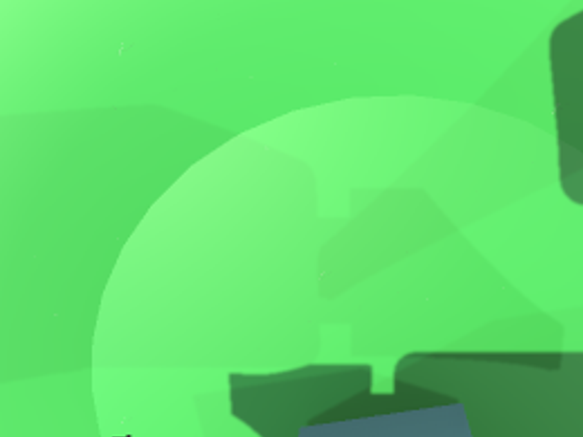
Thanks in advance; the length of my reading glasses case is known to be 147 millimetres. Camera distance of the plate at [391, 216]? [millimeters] 147
